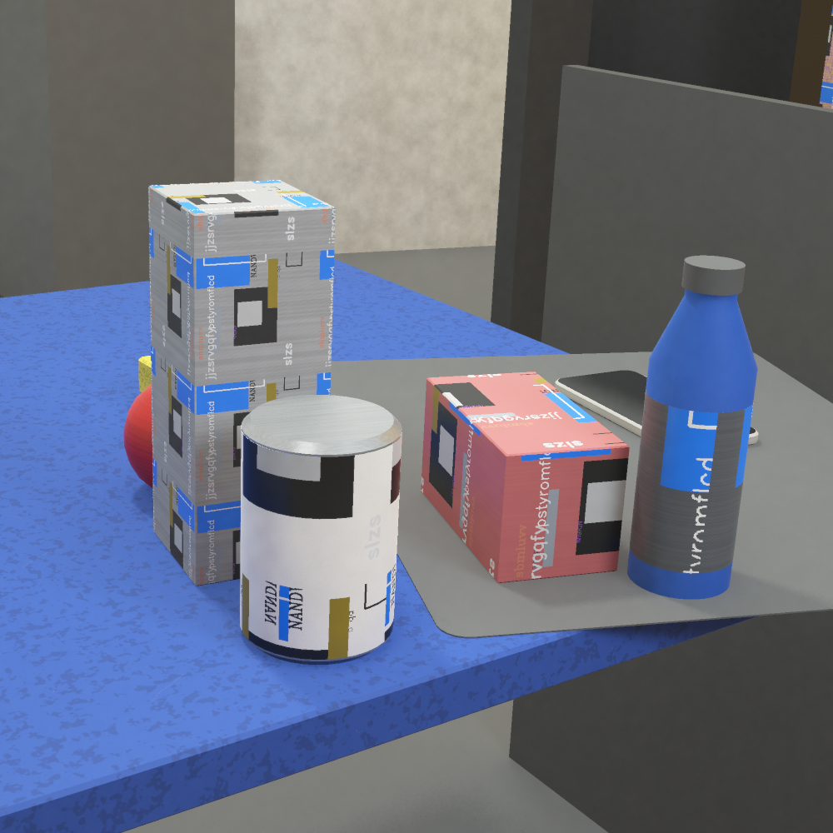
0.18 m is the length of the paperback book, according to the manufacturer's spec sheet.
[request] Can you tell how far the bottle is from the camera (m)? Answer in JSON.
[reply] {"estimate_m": 0.73}
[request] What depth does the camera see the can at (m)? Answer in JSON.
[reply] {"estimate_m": 0.65}
